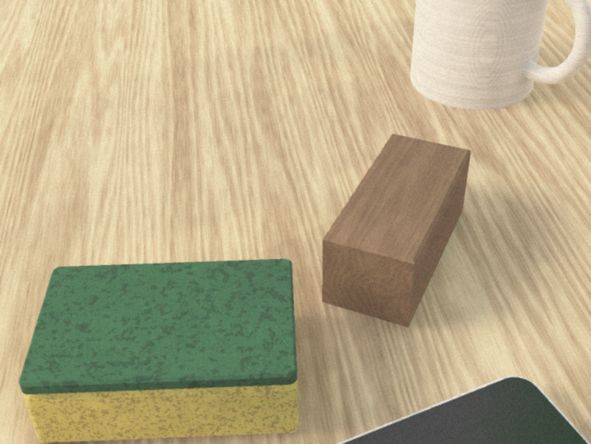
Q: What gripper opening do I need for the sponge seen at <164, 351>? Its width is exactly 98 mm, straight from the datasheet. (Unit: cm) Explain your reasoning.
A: Real size = 9.8 cm (your figure)
There's nothing to calculate: the width is 9.8 cm.
